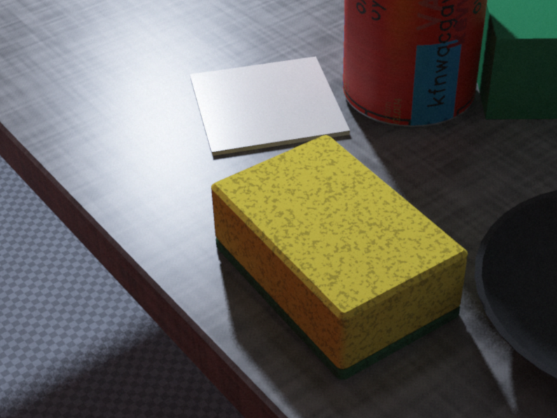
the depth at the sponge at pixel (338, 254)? 41.9 centimetres
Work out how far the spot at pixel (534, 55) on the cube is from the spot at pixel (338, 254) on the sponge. 18 centimetres
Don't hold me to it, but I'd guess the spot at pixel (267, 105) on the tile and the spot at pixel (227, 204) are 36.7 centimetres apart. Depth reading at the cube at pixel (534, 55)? 52.5 centimetres
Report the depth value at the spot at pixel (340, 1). 65.2 centimetres
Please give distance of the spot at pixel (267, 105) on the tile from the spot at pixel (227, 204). 12.9 centimetres
